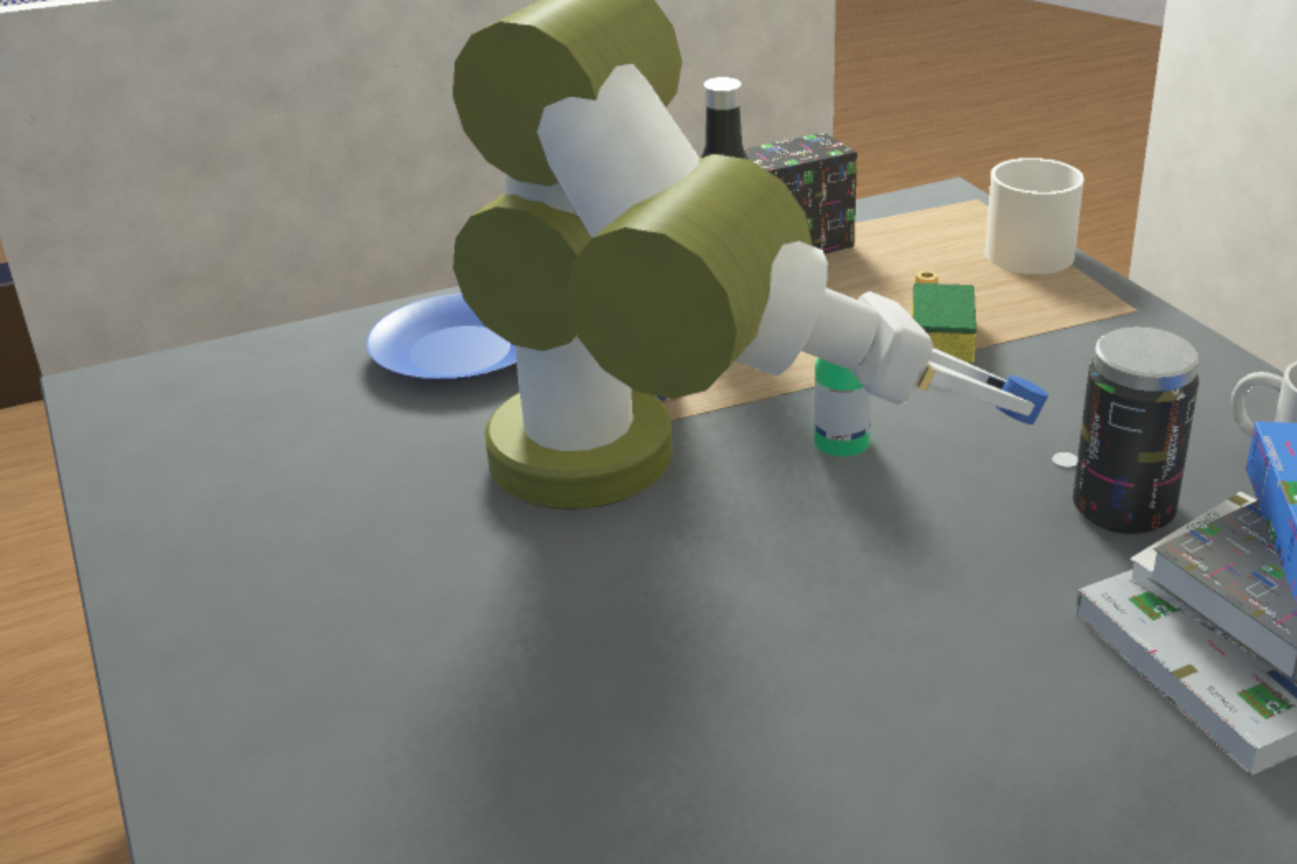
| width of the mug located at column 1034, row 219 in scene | 88 mm |
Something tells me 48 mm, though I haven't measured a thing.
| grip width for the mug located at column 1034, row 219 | 88 mm |
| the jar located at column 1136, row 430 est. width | 75 mm |
